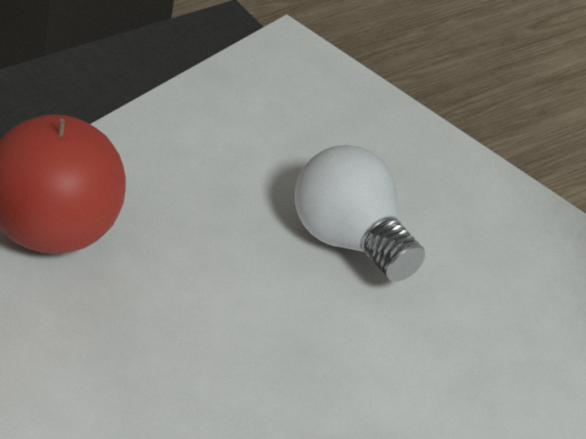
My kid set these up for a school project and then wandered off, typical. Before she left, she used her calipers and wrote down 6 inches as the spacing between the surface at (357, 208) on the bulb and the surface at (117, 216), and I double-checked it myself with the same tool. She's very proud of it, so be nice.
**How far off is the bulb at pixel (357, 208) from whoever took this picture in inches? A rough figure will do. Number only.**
52

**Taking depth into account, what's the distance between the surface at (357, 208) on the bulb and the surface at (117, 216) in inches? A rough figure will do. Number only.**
6

